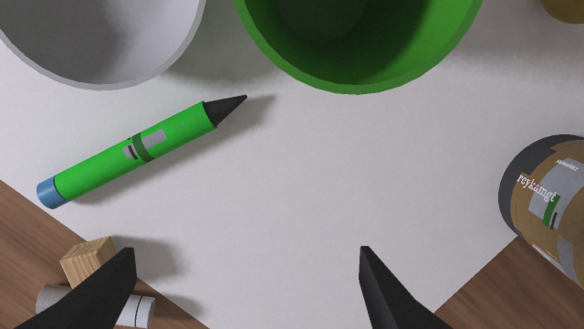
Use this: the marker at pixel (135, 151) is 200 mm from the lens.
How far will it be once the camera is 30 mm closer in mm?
170 mm.

